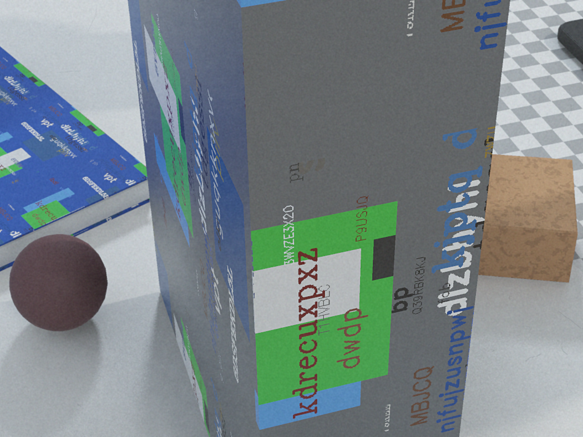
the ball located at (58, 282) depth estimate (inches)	17.9
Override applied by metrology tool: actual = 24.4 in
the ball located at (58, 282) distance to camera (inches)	24.4
